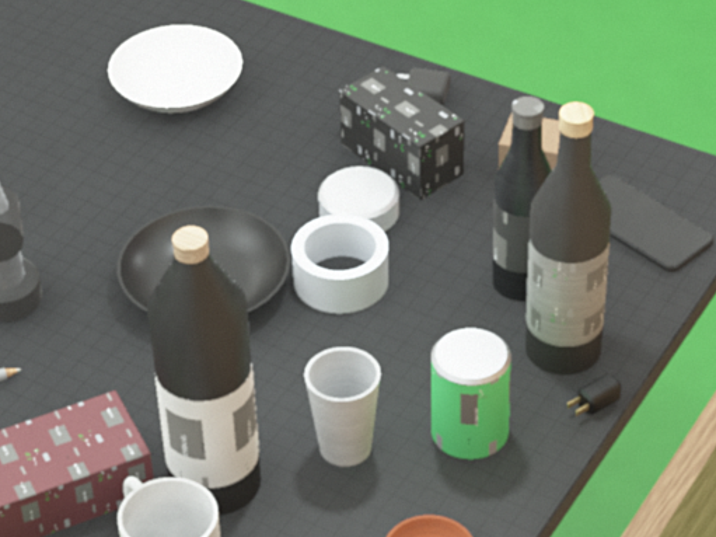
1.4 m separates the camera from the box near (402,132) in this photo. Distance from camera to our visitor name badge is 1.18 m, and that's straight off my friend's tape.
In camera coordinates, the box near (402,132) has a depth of 1.4 m.
